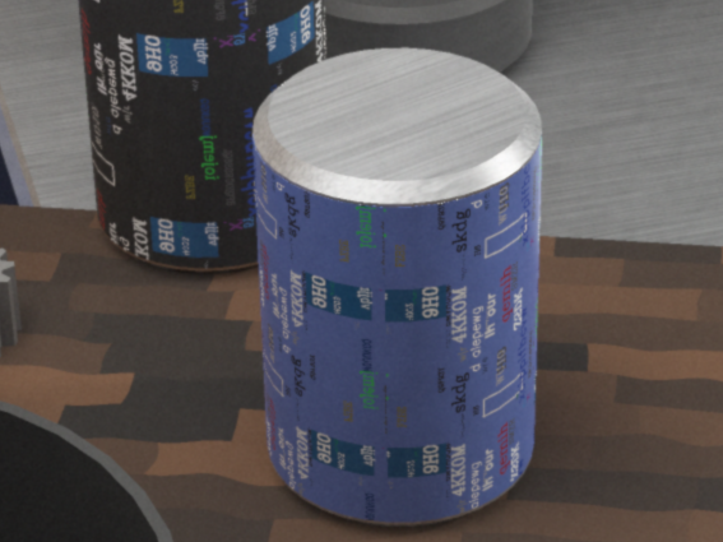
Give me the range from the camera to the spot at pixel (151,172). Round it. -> Around 30 inches.
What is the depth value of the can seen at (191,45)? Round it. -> That's 29 inches.
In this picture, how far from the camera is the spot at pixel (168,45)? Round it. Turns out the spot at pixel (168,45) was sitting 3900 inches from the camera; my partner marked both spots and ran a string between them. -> About 29 inches, going by the photo. Is 3900 inches a typo?
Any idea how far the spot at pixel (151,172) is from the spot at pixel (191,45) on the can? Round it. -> Around 2 inches.
